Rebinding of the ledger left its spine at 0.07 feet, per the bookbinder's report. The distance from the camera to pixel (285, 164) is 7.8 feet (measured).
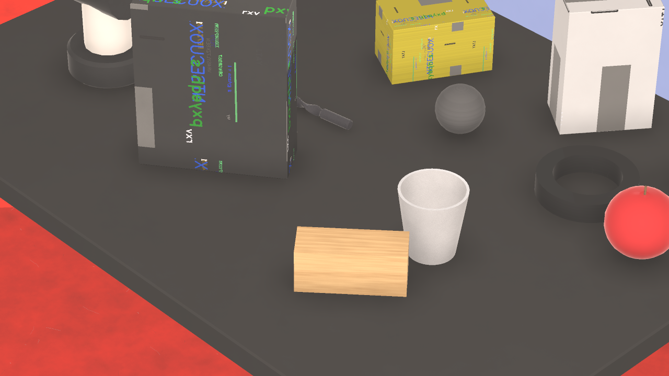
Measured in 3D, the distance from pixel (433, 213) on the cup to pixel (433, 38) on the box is 1.2 feet.
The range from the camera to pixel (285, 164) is 7.8 feet.
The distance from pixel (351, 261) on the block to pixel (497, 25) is 1.8 feet.
